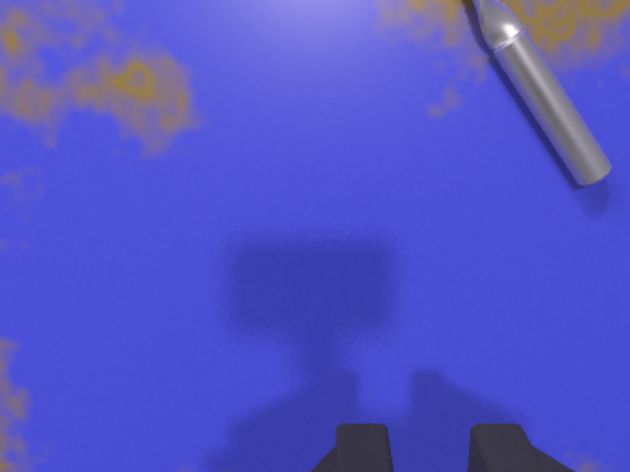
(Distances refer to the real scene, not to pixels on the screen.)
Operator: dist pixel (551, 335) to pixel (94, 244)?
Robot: ~13.8cm
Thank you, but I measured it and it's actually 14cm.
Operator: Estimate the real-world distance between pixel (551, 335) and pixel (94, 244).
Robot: The answer is 14cm.
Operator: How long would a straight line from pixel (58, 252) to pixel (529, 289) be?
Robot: It comes to 13.9cm.
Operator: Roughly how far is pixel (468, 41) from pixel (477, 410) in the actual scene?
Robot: It comes to 11.3cm.
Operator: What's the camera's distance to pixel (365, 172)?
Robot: Depth: 15.5cm.
